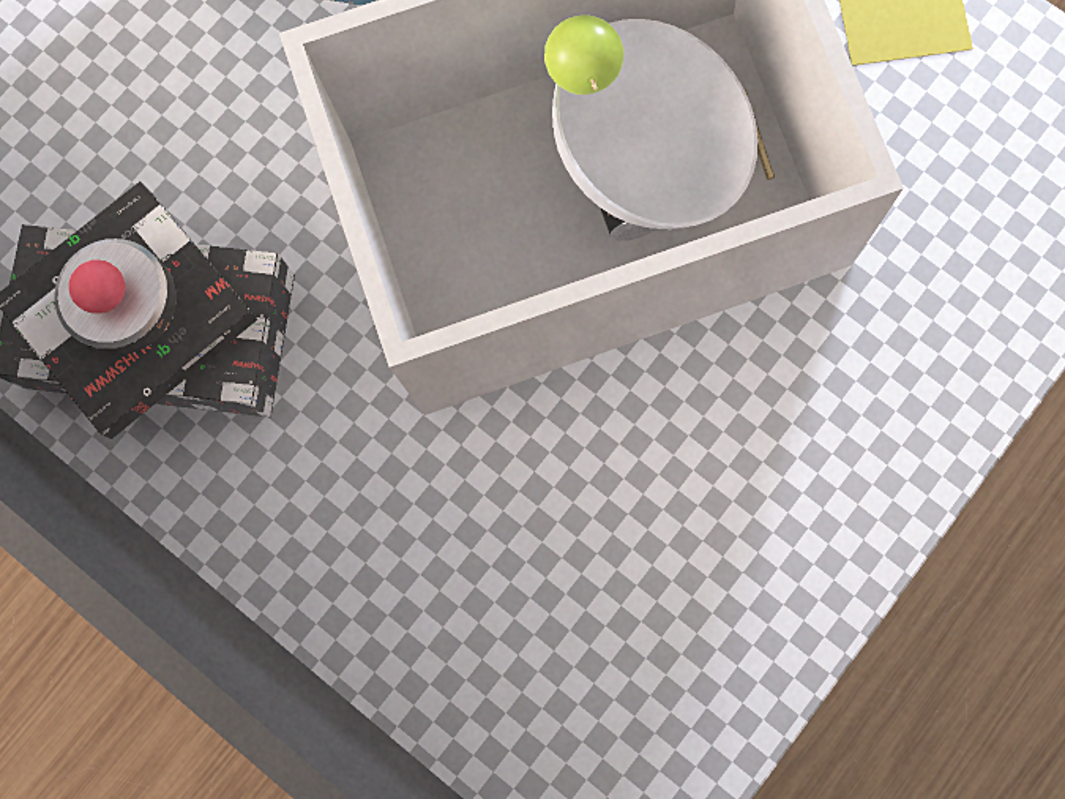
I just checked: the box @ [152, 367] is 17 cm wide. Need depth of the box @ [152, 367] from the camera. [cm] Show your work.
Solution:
True size = 17.0 cm (given)
Opposite edges: (49, 370), (199, 250)
Size in the image = √((199 − 49)² + (370 − 250)²) = 192 px
Focal length ≈ 1500 px
Distance from the camera = focal length × true size ÷ size in the image = 1500 × 17.0 ÷ 192 = 132.8 cm
